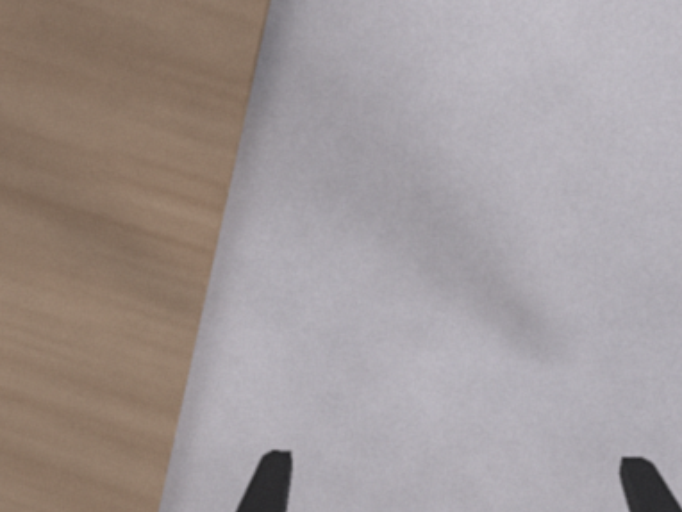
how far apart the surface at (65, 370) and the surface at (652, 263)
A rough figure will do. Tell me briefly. Straight-line distance, the surface at (65, 370) to the surface at (652, 263): 0.11m.
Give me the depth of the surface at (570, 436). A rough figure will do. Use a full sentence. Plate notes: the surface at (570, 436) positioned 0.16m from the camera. The surface at (570, 436) is at a depth of 0.16m.
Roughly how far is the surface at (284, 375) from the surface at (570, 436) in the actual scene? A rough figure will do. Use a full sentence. A straight line from the surface at (284, 375) to the surface at (570, 436) would be 0.05m long.
